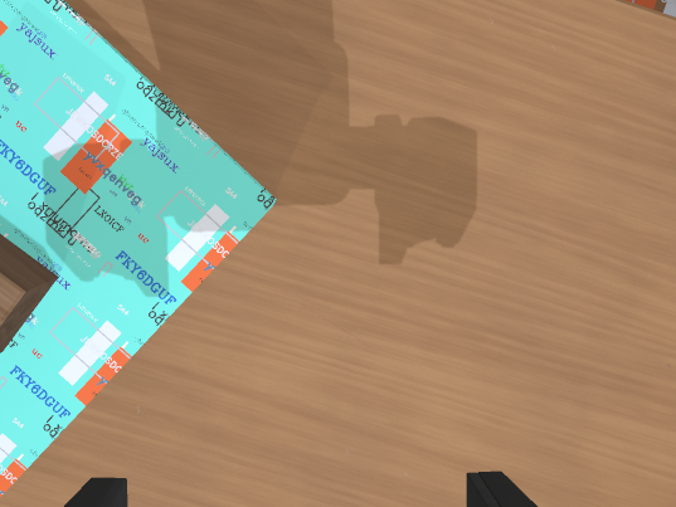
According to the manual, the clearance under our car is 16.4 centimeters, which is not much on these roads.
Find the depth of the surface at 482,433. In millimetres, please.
313

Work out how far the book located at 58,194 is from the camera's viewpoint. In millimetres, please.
265

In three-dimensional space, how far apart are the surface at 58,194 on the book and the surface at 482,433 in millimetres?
201

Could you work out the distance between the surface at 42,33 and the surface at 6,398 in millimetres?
140

